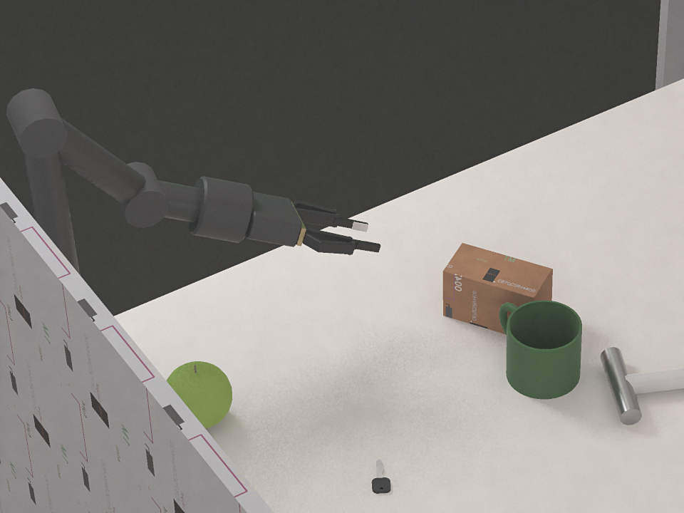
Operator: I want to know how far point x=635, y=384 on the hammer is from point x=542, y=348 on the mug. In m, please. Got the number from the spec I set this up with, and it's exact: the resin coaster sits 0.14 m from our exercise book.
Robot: About 0.14 m
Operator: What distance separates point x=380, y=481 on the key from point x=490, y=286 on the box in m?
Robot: About 0.3 m
